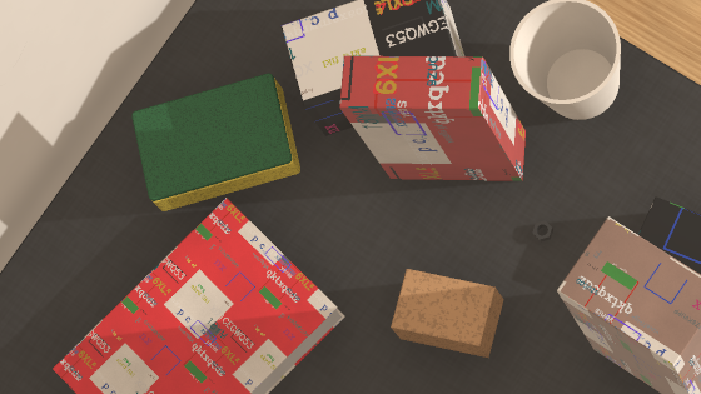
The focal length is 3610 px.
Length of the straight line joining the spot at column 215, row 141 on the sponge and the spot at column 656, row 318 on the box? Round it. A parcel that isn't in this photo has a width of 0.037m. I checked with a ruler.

0.4m

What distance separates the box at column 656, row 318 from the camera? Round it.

2.4m

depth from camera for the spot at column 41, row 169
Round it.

2.7m

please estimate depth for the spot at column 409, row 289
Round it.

2.6m

